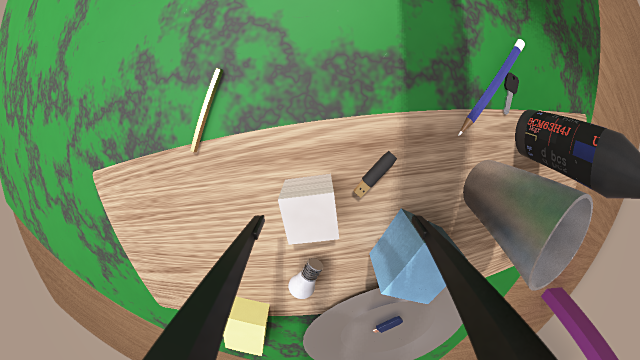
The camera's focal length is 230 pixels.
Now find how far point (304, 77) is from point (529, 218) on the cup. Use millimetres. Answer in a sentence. In the real scene, point (529, 218) on the cup and point (304, 77) are separated by 189 millimeters, point to point.
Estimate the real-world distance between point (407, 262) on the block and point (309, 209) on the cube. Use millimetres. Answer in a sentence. The direct distance between point (407, 262) on the block and point (309, 209) on the cube works out to 84 millimeters.
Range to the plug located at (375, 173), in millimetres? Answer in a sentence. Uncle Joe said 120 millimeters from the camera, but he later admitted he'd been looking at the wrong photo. In camera coordinates, the plug located at (375, 173) has a depth of 177 millimeters.
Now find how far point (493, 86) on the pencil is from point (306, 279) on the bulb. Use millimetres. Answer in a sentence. The straight-line distance between point (306, 279) on the bulb and point (493, 86) on the pencil is 250 millimeters.
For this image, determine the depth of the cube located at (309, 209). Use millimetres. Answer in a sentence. Relative to the camera, the cube located at (309, 209) sits at a depth of 158 millimeters.
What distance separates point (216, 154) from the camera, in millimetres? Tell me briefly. The depth of point (216, 154) is 182 millimeters.
